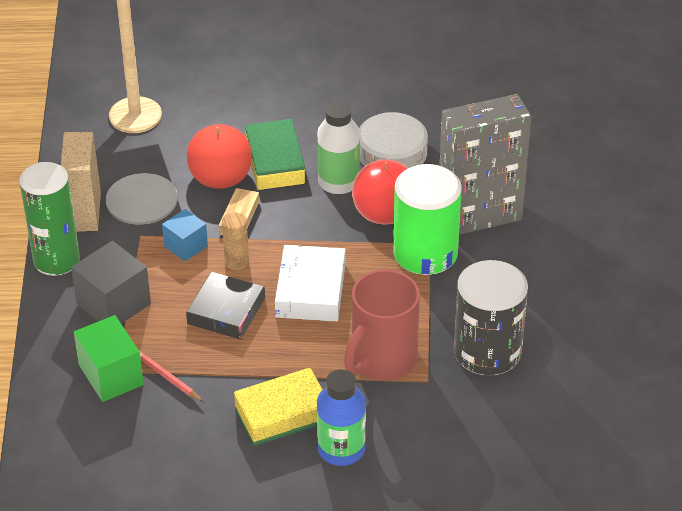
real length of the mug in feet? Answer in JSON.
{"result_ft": 0.4}
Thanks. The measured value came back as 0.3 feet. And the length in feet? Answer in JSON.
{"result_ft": 0.3}
